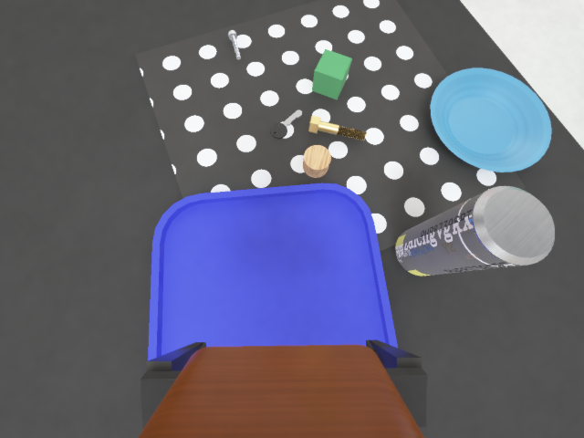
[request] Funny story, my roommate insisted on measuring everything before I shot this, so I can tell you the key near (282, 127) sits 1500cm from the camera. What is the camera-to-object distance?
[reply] Roughly 33.1cm. The 1500cm figure must have the wrong number or unit.
